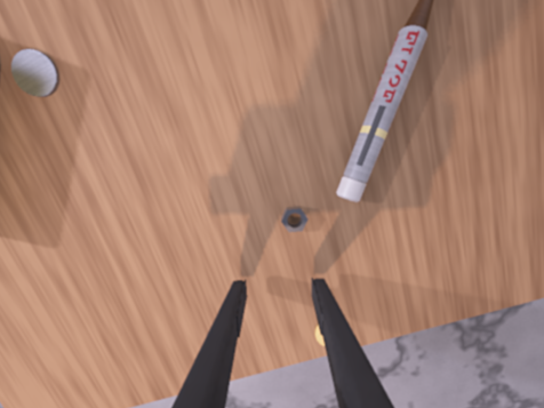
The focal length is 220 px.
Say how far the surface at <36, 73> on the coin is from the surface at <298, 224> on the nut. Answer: Around 5.9 in.
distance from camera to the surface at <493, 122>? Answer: It's 4.6 in away.
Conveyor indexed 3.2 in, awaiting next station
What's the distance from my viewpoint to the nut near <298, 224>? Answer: Close to 4.9 in.
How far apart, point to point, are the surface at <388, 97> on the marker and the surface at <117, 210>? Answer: About 6 in apart.
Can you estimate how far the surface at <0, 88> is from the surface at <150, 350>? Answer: I get 6.5 in.
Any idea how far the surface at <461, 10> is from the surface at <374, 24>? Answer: Roughly 1.7 in.
